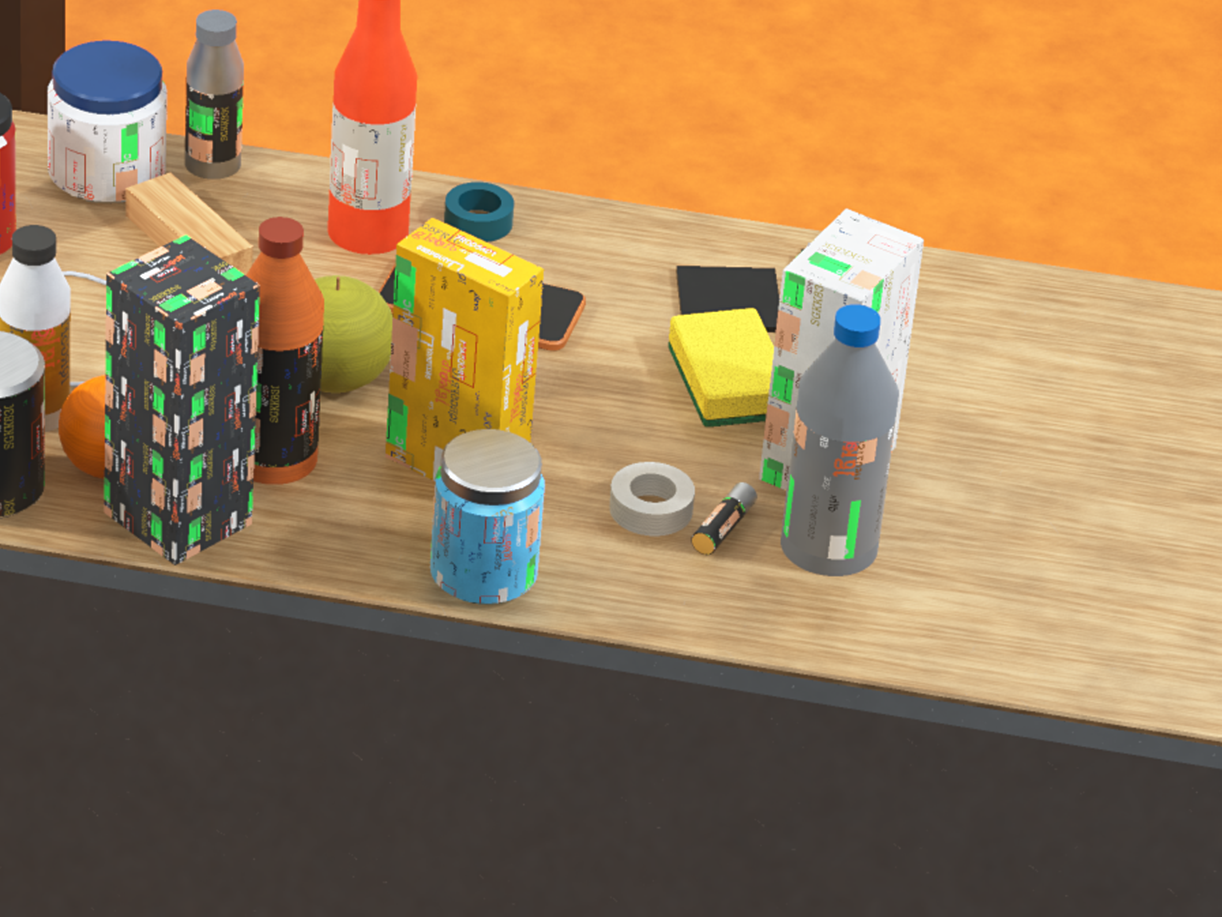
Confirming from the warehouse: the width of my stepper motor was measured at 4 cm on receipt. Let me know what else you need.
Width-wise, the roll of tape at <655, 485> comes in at 6 cm.
